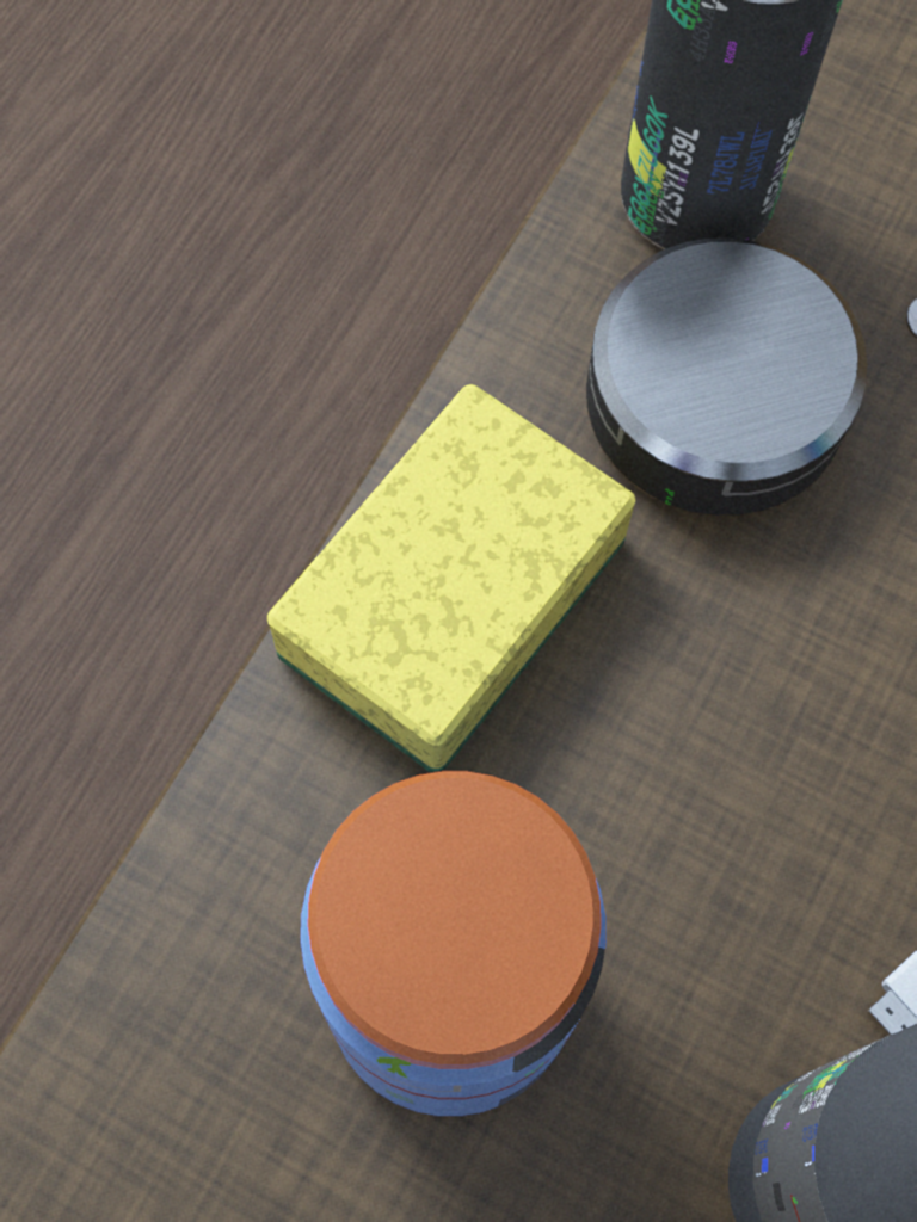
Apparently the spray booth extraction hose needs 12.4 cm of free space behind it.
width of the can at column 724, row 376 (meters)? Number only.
0.083
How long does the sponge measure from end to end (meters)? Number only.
0.102
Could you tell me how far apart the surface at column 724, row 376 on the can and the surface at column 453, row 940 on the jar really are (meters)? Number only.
0.223
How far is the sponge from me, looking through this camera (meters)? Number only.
0.497
